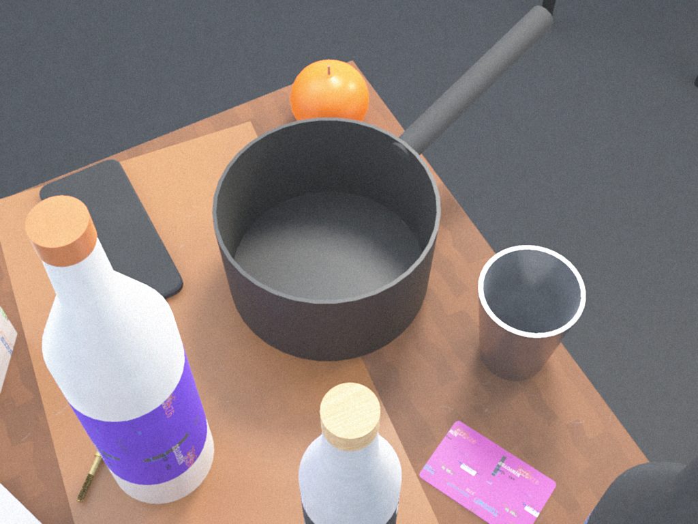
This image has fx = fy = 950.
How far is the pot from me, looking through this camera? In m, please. Maybe 0.814 metres.
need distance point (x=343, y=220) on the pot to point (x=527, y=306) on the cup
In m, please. Around 0.176 metres.
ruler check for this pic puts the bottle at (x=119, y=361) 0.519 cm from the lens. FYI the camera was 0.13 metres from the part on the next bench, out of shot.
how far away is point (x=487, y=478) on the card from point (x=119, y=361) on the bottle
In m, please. Roughly 0.305 metres.
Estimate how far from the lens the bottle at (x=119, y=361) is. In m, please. It looks closer to 0.519 metres, so I'd double-check that 0.519 cm.
